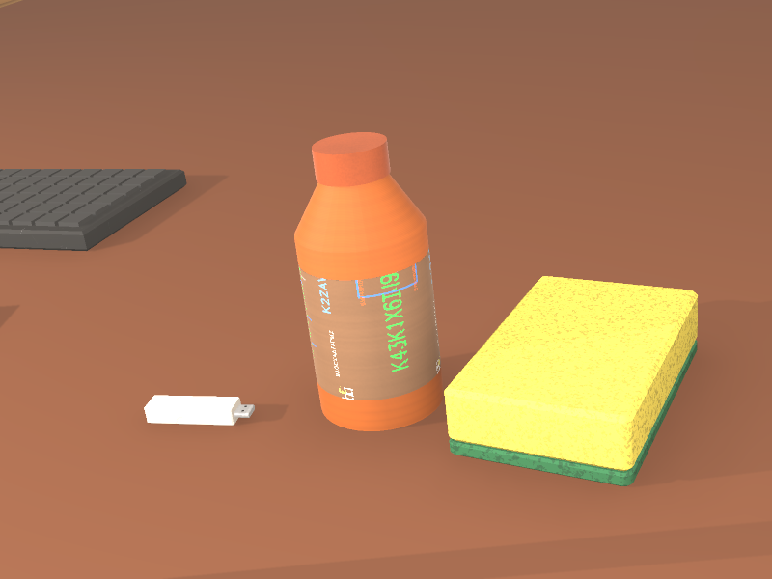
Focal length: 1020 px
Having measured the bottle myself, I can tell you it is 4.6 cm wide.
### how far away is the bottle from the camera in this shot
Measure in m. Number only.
0.346

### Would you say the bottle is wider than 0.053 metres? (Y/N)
N

